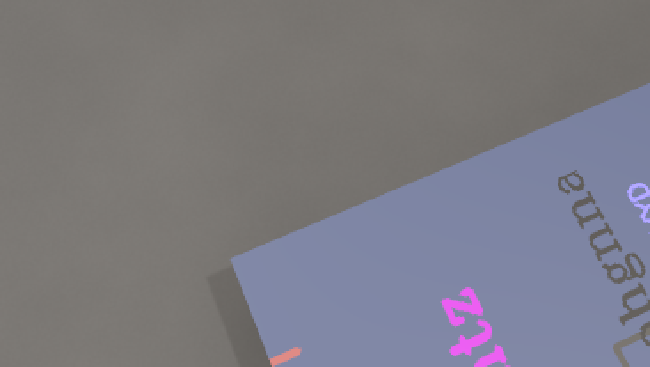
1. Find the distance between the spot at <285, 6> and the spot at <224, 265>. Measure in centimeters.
6.9
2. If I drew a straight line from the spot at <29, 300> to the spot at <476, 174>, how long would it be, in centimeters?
10.4
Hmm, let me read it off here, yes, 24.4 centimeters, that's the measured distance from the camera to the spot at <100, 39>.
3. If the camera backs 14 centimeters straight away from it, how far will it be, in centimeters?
38.4
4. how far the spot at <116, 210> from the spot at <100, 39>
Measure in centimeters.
4.6
